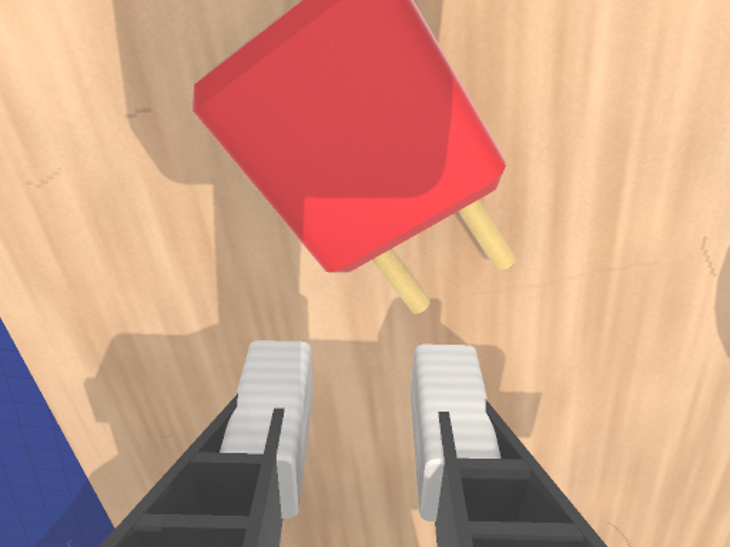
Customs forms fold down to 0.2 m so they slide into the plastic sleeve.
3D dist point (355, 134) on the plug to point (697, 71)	0.06 m
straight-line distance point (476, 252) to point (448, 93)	0.04 m
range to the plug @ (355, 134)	0.09 m
